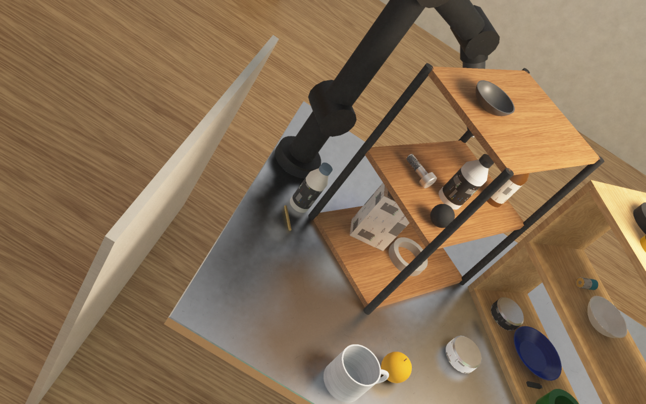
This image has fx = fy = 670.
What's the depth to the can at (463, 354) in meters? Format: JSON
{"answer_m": 1.58}

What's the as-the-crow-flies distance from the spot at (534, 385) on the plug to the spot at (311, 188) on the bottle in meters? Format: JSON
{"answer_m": 0.73}

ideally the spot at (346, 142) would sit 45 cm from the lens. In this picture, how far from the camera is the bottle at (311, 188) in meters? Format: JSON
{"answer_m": 1.6}

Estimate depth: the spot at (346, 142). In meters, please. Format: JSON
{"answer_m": 1.95}

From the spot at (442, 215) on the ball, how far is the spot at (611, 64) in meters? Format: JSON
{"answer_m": 3.29}

